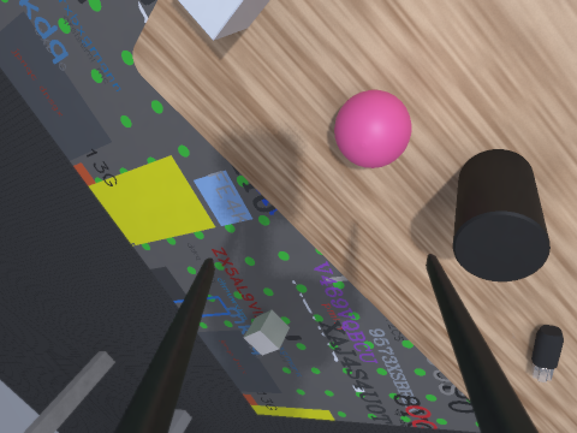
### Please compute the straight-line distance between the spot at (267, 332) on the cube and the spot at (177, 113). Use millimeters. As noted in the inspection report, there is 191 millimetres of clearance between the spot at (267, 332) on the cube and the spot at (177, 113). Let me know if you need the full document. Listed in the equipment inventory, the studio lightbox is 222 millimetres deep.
191

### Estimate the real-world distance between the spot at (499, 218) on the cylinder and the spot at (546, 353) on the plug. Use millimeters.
153

